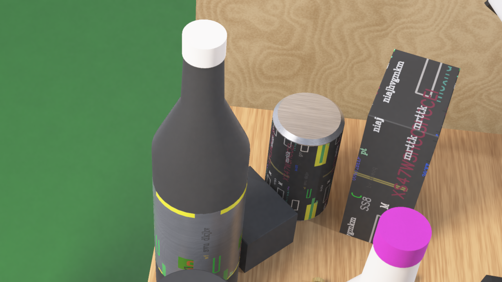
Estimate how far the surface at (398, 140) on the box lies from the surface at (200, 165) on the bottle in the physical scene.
Roughly 189 millimeters in a straight line.
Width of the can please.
roughly 64 millimeters
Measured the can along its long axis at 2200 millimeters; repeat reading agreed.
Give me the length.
That 2200 millimeters doesn't fit this picture. I'd estimate 112 millimeters.
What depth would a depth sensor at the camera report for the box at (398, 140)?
The camera is 722 millimeters from the box at (398, 140).
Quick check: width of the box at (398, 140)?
Close to 61 millimeters.
